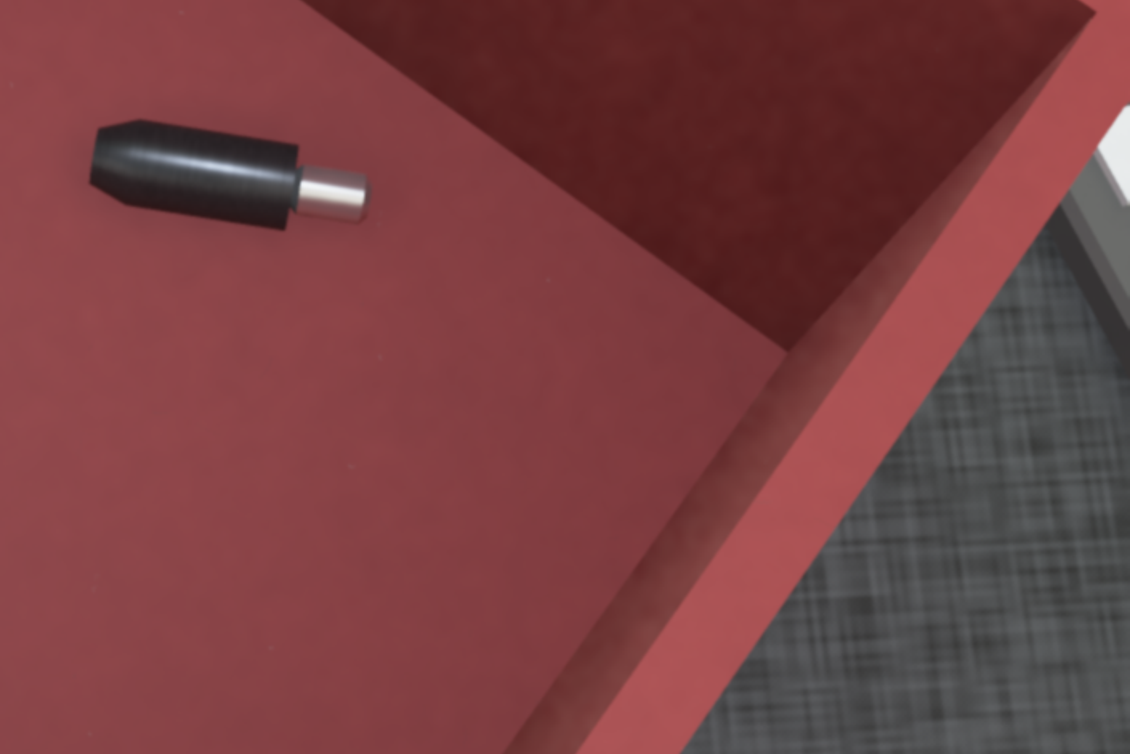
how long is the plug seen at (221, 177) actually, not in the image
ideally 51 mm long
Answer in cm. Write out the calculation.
Depth: about 50.8 cm
Edges: (94, 156), (369, 200)
Size in pixels = sqrt((369 - 94)^2 + (200 - 156)^2) = 278 px
Focal length: about 2880 px
Real size = depth * size in pixels / focal length = 50.8 * 278 / 2880 = 4.9 cm
